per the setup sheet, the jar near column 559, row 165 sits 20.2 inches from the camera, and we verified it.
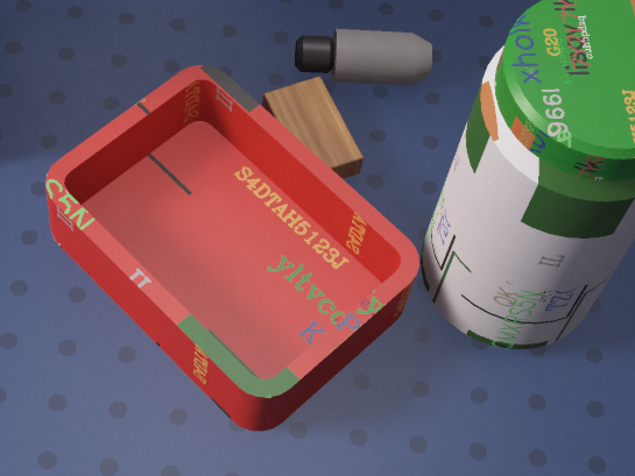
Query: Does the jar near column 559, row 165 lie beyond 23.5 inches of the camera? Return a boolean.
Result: False
